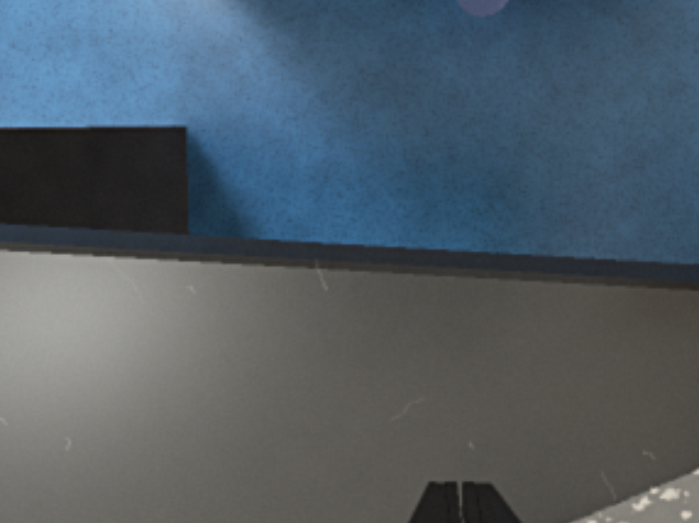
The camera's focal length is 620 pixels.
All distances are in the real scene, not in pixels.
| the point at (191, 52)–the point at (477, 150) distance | 0.495 meters |
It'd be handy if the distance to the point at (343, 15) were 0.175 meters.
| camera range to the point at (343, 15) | 1.003 meters |
